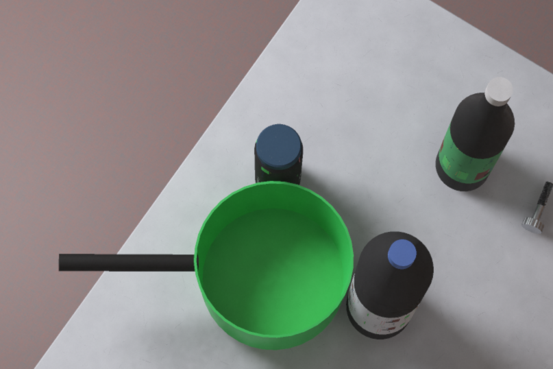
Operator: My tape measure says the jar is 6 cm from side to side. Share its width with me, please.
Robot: 6 cm wide.
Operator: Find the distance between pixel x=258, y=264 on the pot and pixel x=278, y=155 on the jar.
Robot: I get 18 cm.
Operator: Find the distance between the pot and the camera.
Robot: That's 175 cm.
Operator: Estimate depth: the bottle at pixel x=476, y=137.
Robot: It's 160 cm away.
